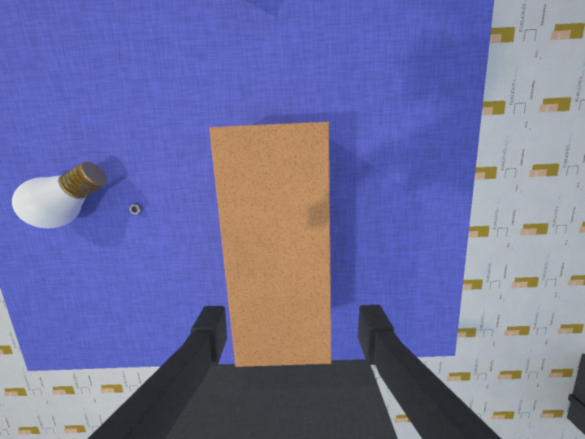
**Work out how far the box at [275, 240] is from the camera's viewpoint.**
about 0.198 metres

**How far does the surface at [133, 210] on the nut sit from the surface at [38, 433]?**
about 1.772 metres

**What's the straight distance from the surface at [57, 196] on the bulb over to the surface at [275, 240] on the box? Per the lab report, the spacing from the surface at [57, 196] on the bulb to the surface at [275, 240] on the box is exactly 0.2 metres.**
0.2 metres

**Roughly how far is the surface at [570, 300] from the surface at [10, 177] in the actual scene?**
about 1.681 metres

